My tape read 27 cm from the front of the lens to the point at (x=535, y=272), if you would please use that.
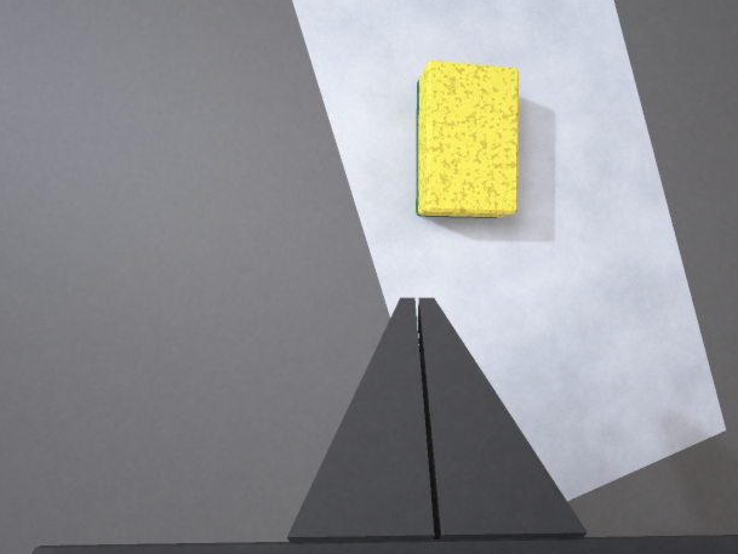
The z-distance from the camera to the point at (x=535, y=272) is 27 cm.
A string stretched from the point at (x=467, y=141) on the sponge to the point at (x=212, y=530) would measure 27.2 cm.
